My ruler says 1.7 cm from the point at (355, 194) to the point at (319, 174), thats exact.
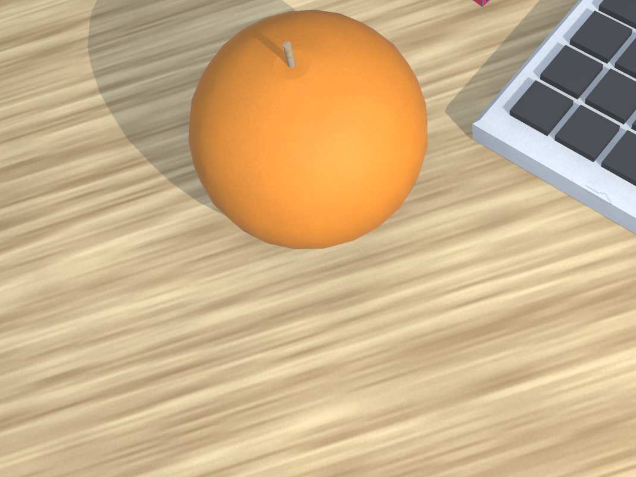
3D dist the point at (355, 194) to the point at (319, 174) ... 1.7 cm
